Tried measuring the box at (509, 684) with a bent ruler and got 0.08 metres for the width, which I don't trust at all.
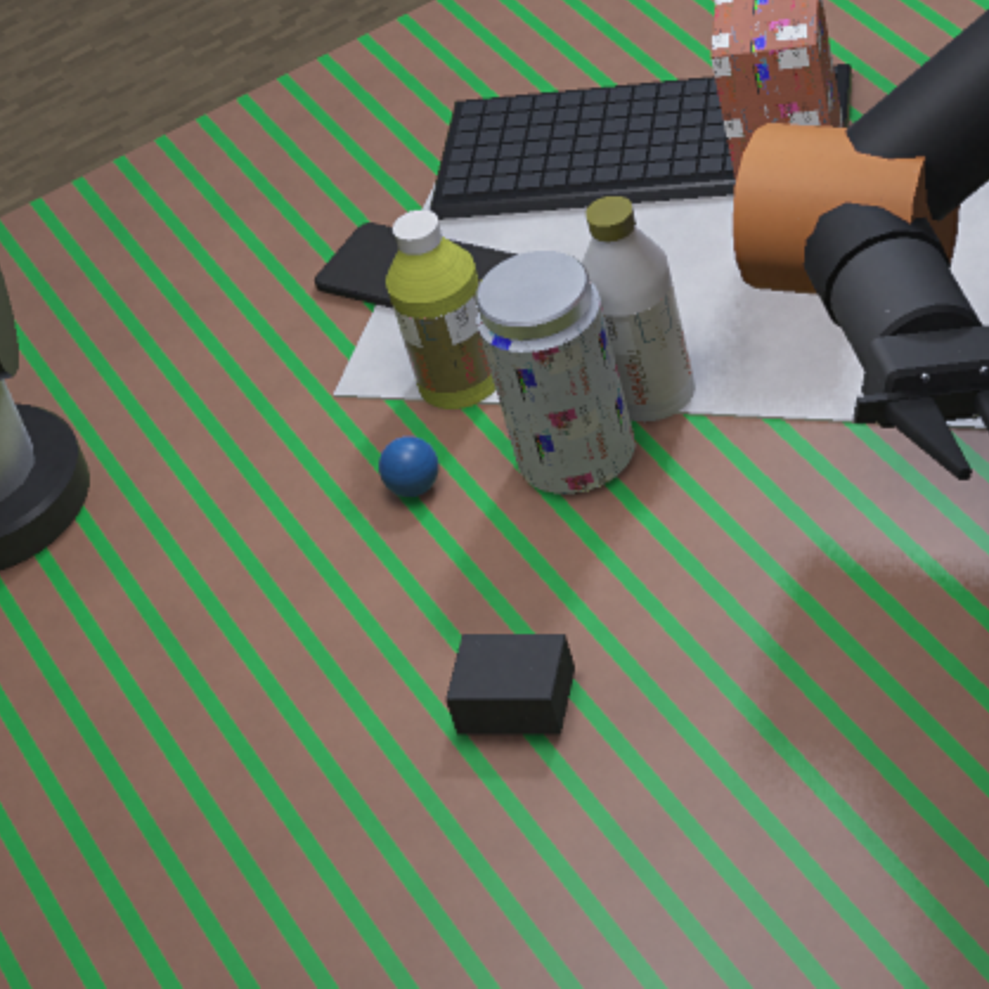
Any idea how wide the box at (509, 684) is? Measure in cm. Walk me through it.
Distance ~ 170.5 cm
Opposite edges: (450, 683), (571, 683)
Span in pixels = 571 - 450 = 121 px
Focal length ~ 2860 px
True span = distance * span in pixels / focal length = 170.5 * 121 / 2860 = 7.2 cm
